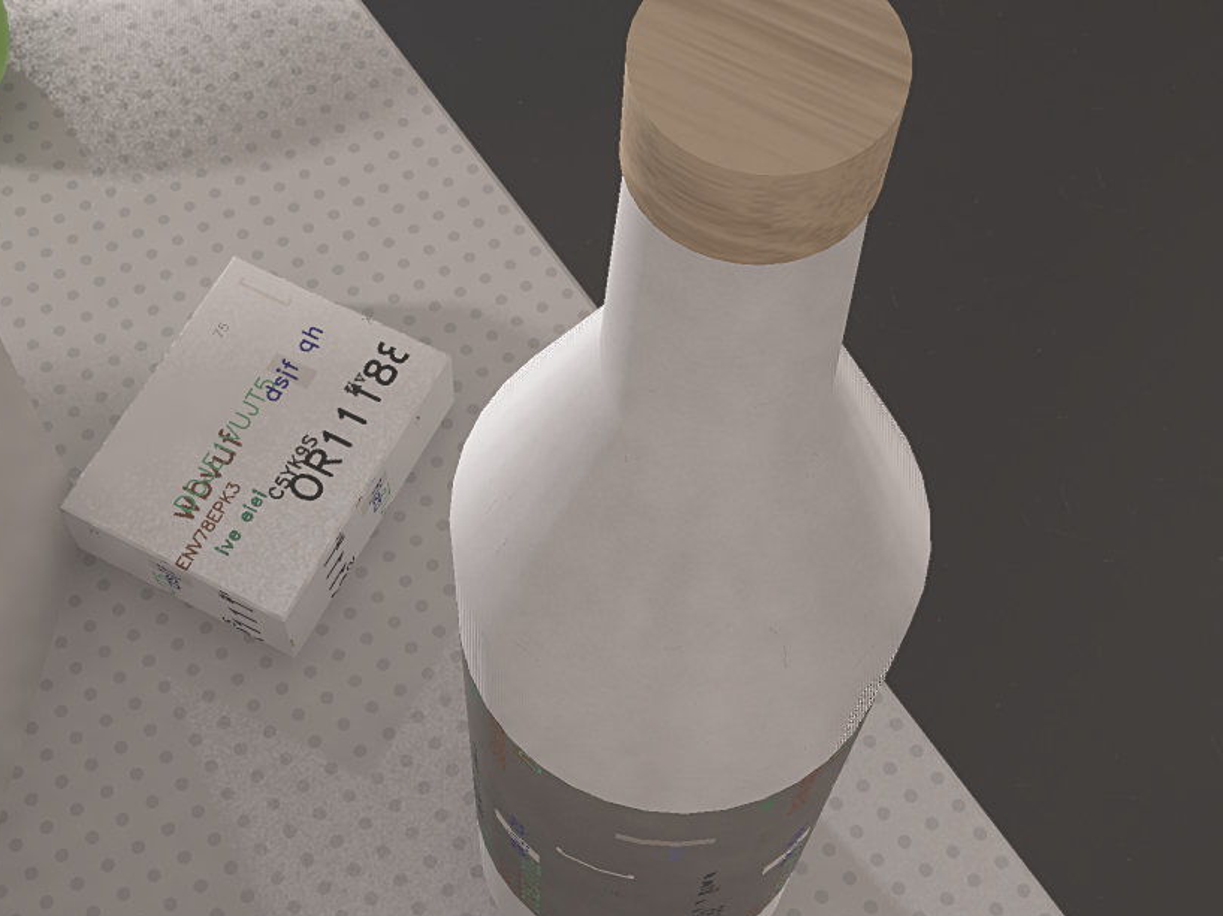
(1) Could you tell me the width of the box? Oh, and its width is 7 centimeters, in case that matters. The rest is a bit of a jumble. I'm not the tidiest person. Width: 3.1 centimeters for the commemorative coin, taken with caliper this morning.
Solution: 7 centimeters.
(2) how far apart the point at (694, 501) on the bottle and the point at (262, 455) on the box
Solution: 24.9 centimeters.
